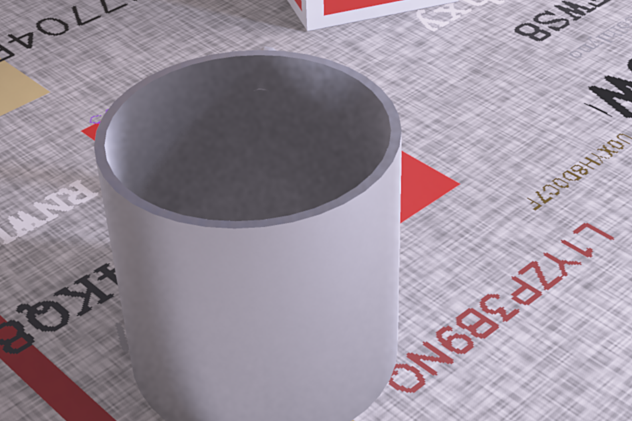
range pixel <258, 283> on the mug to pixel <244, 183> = 89 mm
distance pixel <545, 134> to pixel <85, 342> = 202 mm
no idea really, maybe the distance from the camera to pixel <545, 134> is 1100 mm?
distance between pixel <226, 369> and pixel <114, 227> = 51 mm
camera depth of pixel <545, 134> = 493 mm
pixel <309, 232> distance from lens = 323 mm
